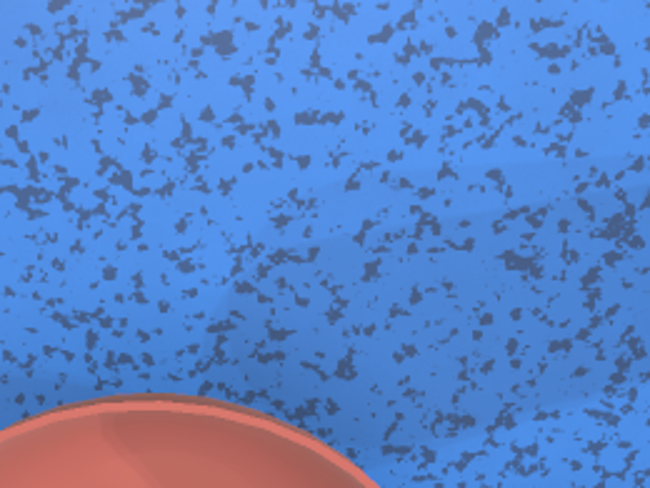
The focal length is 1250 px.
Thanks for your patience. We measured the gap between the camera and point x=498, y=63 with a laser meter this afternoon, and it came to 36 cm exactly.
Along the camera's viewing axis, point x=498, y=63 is 36 cm out.
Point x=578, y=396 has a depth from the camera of 41.1 cm.
